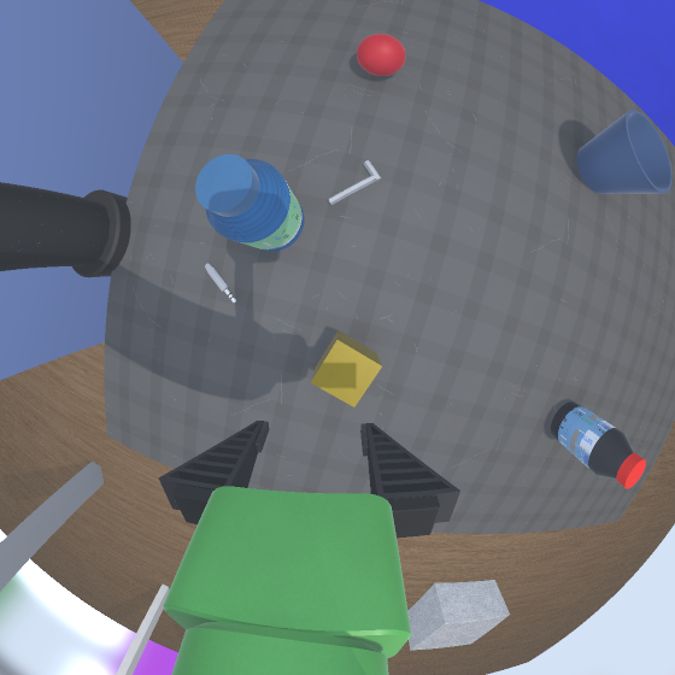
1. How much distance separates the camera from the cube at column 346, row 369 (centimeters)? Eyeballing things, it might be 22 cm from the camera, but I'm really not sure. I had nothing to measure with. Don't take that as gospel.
Approx. 21.1 cm
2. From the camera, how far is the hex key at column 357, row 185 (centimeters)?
Approx. 21.5 cm
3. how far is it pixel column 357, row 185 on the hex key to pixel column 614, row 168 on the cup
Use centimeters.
Approx. 24.5 cm
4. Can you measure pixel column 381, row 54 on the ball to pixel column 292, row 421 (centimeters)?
Approx. 32.9 cm
